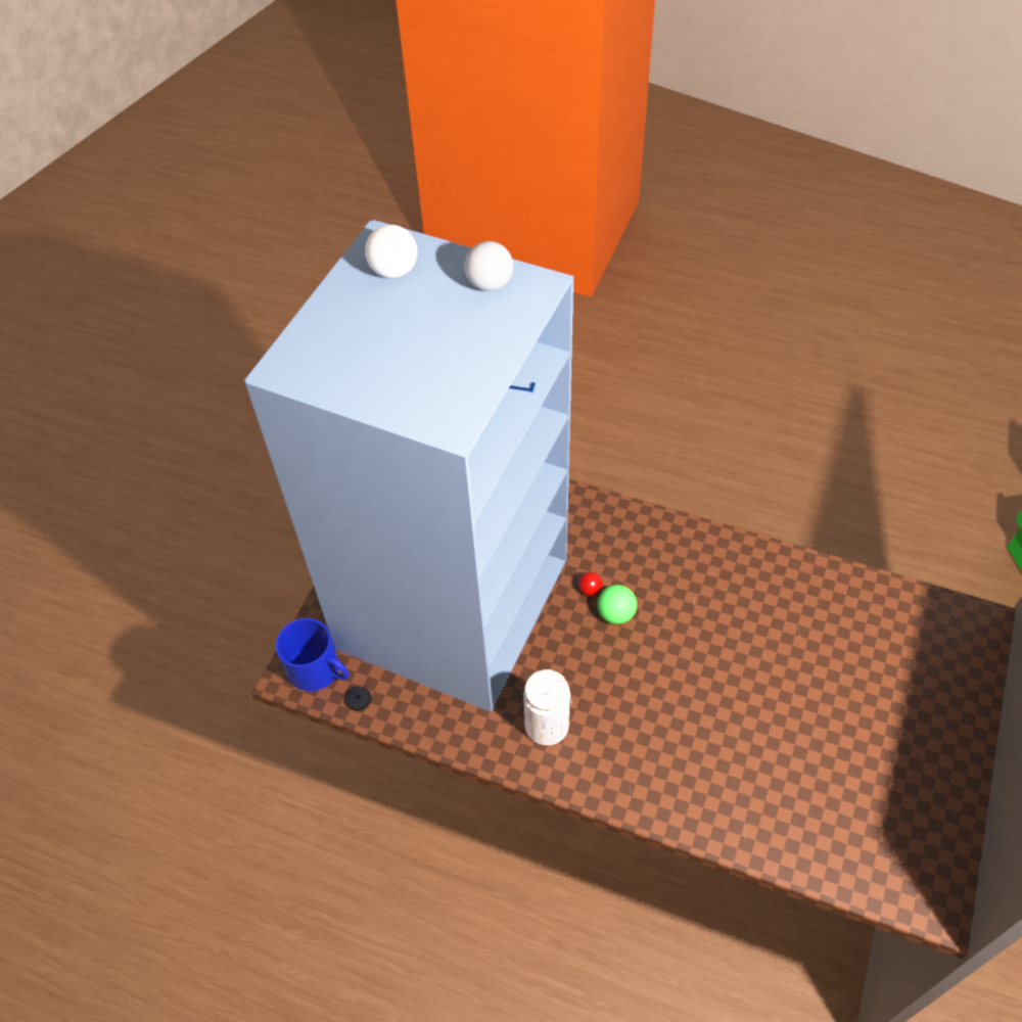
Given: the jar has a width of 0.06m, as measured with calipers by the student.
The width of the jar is 0.06m.
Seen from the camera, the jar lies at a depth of 1.46m.
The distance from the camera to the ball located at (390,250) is 1.21m.
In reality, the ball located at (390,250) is 0.06m wide.
